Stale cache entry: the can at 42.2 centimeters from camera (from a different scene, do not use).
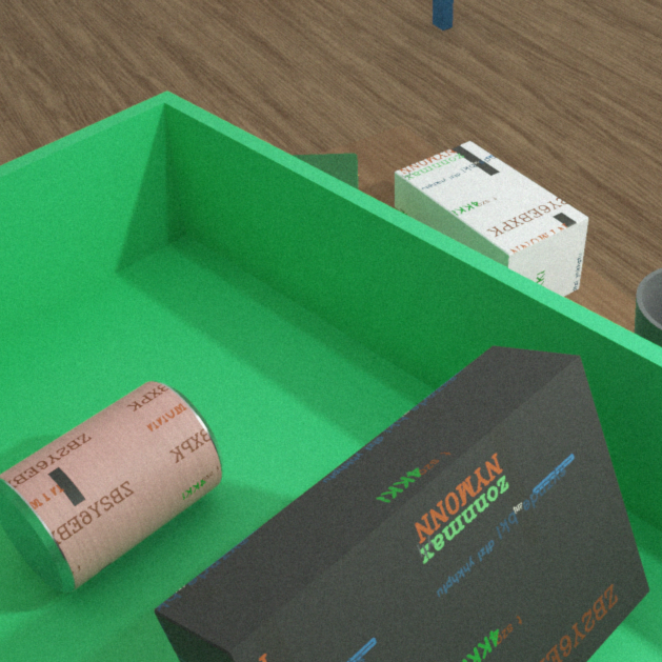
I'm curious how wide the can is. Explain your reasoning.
Distance ≈ 57.3 cm
Endpoints: (73, 428), (145, 537)
Apparent size = sqrt((145 - 73)^2 + (537 - 428)^2) = 131 px
Focal length ≈ 1050 px
Physical size = distance * apparent size / focal length = 57.3 * 131 / 1050 = 7.1 cm
